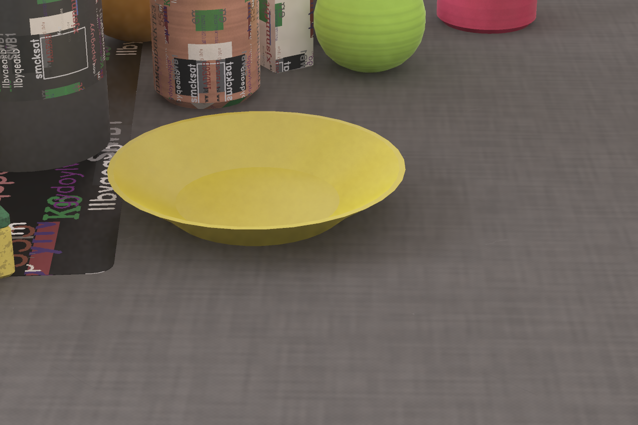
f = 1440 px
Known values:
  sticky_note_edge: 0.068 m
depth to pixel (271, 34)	0.897 m.
